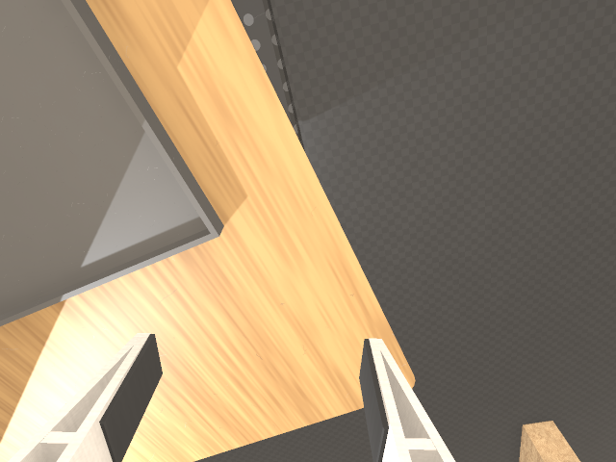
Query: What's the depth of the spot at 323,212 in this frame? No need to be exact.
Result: 0.2 m
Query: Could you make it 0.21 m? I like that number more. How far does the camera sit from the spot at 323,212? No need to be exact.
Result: 0.2 m
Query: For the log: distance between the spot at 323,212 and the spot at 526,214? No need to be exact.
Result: 1.04 m
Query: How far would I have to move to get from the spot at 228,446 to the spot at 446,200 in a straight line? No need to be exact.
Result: 0.88 m
